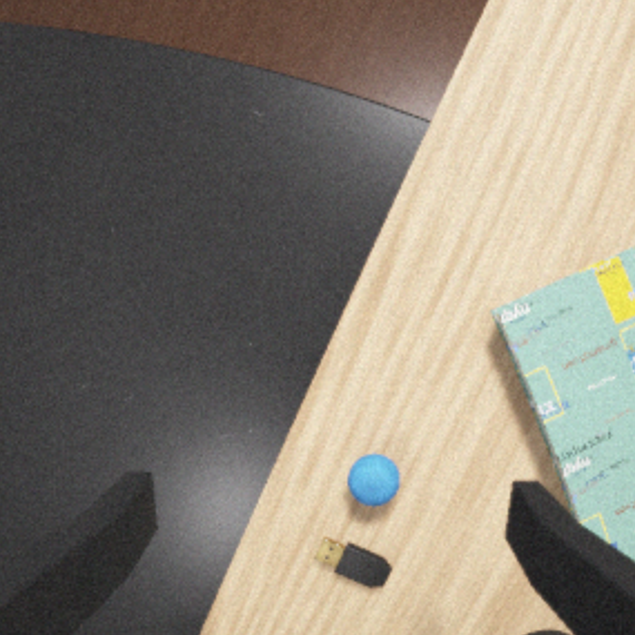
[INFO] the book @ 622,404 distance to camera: 239 mm
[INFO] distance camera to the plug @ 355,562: 270 mm
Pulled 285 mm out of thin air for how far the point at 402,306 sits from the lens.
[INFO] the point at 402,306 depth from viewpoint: 274 mm
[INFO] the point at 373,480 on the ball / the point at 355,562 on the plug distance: 52 mm
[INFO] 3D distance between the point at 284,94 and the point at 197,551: 244 mm
